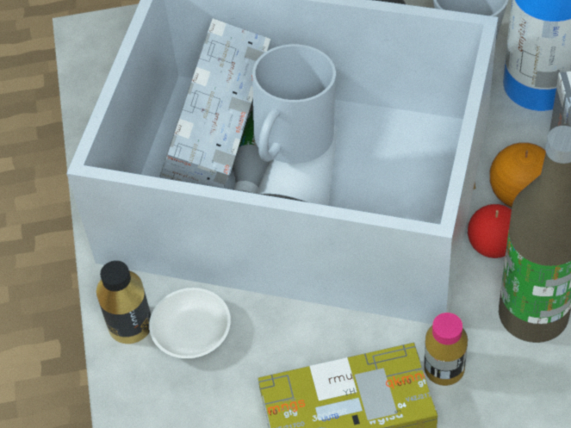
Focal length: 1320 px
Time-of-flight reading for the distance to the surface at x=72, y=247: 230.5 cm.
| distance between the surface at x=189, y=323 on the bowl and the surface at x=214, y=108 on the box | 23.9 cm |
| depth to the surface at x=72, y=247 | 230.5 cm |
